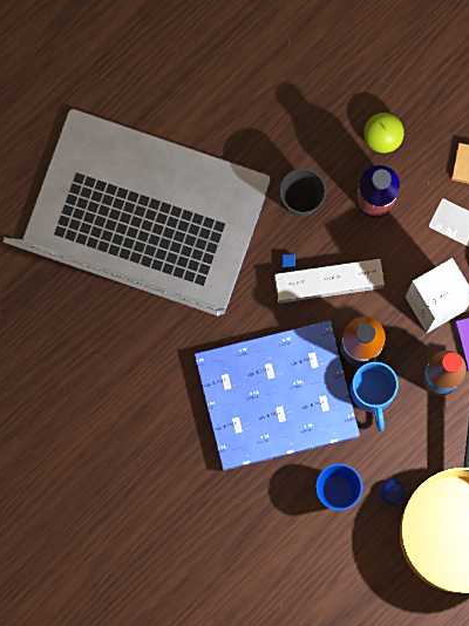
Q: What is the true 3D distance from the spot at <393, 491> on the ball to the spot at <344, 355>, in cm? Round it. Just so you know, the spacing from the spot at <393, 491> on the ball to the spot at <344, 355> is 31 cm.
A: The segment joining the spot at <393, 491> on the ball and the spot at <344, 355> has a length of 31 cm.
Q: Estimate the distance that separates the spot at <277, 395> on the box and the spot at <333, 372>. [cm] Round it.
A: A straight line from the spot at <277, 395> on the box to the spot at <333, 372> would be 13 cm long.
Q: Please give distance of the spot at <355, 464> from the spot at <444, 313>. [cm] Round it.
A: Going straight from the spot at <355, 464> to the spot at <444, 313> covers 41 cm.
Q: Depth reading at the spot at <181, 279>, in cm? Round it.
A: The distance between the lens and the spot at <181, 279> is 575 cm.
